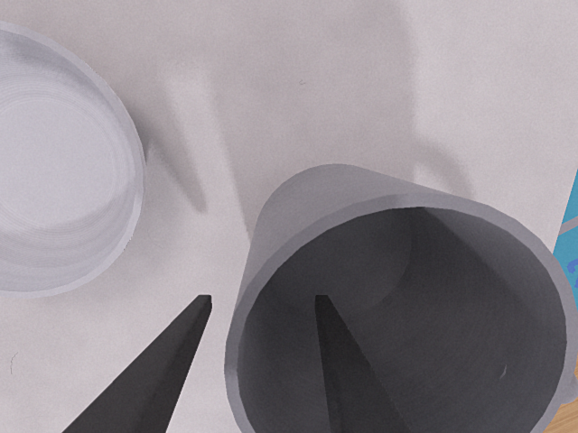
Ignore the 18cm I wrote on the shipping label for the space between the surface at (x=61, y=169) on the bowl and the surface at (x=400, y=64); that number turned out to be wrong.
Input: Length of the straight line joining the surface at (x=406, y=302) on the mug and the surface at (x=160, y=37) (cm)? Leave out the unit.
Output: 16.8
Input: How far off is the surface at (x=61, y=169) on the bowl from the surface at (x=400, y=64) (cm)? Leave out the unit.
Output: 16.7
